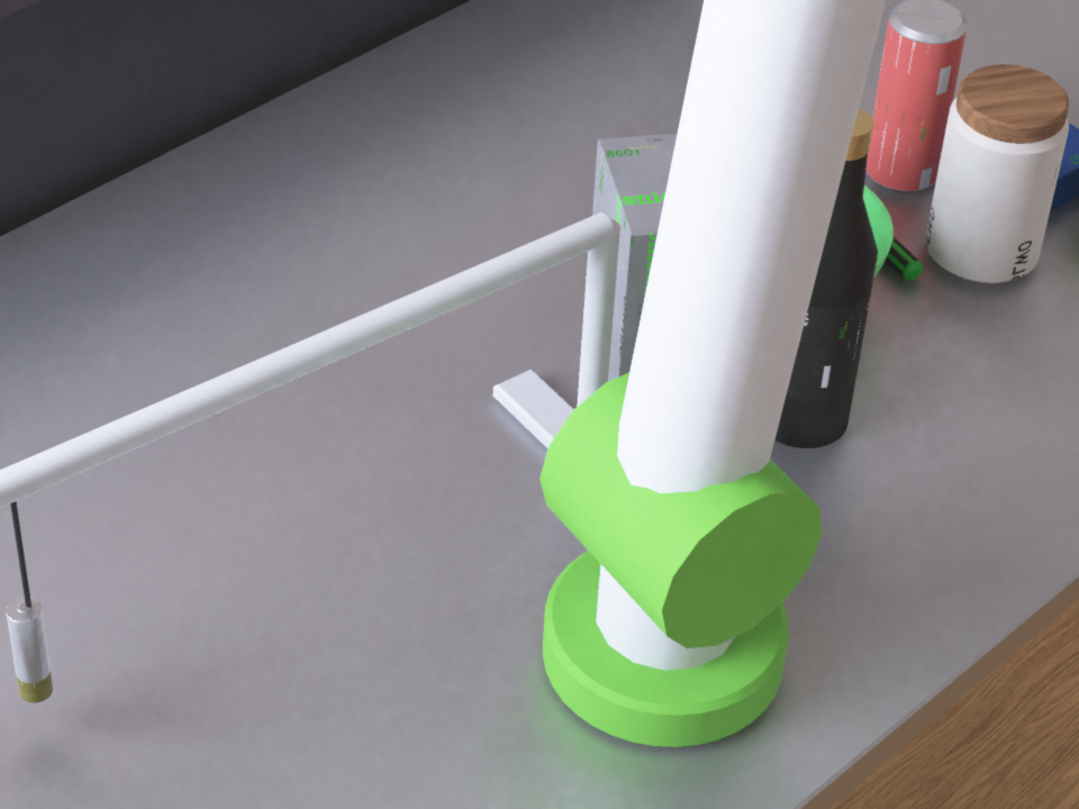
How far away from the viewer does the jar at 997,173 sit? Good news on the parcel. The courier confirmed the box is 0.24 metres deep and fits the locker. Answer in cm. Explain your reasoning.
Actual span ≈ 14.7 cm
Endpoints: (973, 281), (1021, 66)
Span in the image = √((1021 - 973)² + (281 - 66)²) = 220 px
Focal length ≈ 2430 px
Depth = focal length · actual span / span in the image = 2430 · 14.7 / 220 = 162.4 cm
